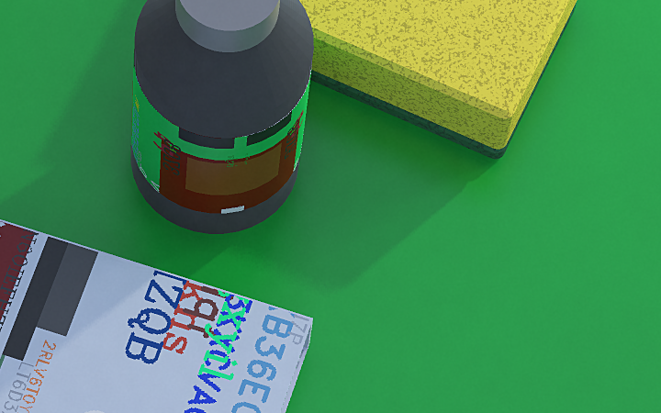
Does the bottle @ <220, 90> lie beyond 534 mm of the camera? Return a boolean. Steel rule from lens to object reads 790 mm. true
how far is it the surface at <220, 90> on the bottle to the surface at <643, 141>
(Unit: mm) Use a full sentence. The distance from the surface at <220, 90> on the bottle to the surface at <643, 141> is 122 mm.
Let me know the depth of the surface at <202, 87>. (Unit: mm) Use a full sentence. The camera sees the surface at <202, 87> at a depth of 790 mm.
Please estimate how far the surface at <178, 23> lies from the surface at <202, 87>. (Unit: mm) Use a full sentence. Between the surface at <178, 23> and the surface at <202, 87>, the distance is 15 mm.
